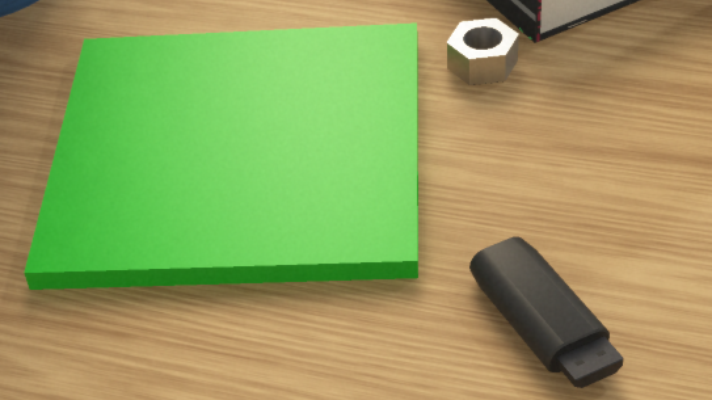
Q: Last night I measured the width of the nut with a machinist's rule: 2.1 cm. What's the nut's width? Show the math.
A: Real size = 2.1 cm (given)
So the width is 2.1 cm.
